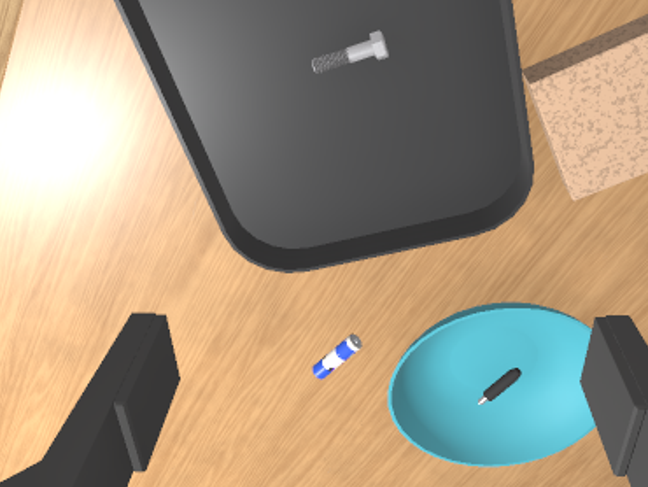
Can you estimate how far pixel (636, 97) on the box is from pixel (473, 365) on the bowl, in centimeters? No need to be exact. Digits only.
27
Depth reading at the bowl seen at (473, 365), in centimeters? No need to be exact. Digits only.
54
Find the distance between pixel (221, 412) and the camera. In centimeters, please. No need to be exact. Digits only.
60
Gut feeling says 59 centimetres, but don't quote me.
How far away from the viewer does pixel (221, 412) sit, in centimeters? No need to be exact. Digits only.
60
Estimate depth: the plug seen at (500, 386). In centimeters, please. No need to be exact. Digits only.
54
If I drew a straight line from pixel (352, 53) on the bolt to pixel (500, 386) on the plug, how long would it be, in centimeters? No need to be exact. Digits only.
33
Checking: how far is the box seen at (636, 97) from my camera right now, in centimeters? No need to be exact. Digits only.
36
